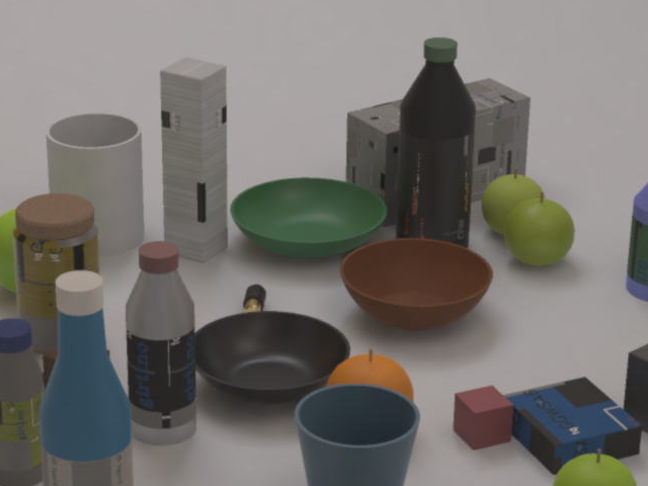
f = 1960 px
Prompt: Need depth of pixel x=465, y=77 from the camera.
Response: About 223 cm.

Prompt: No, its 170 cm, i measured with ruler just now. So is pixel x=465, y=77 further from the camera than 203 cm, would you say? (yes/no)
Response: no

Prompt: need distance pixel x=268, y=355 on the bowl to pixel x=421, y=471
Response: 16 cm

